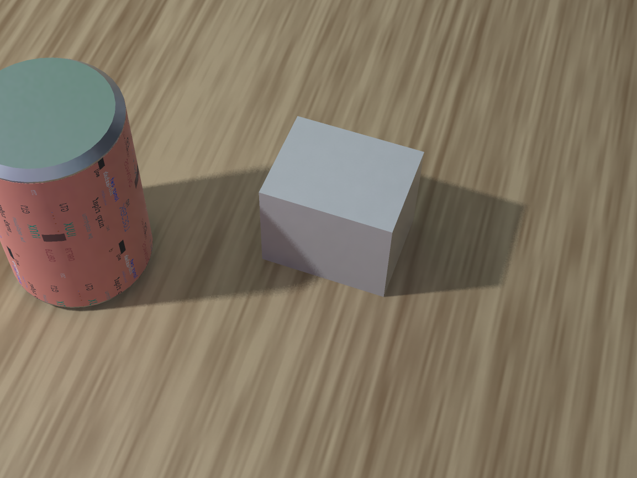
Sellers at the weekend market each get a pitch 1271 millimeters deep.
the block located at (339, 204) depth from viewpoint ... 479 millimeters.
